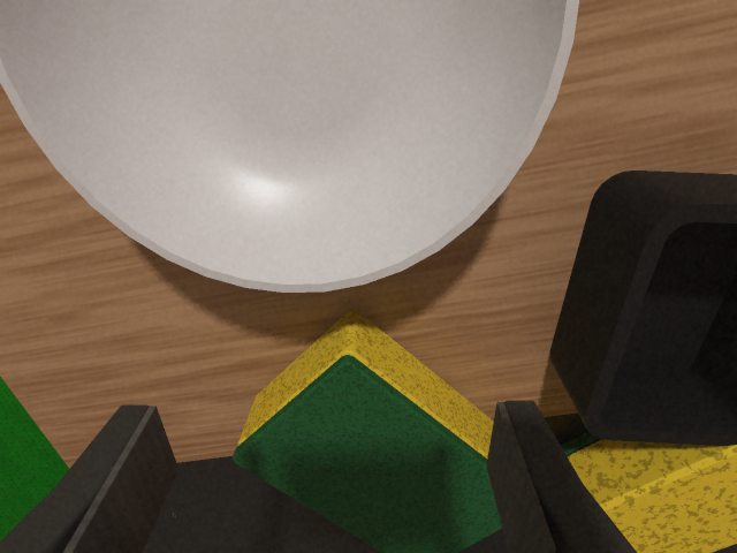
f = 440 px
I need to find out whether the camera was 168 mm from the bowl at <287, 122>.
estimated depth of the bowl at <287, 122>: 150 mm
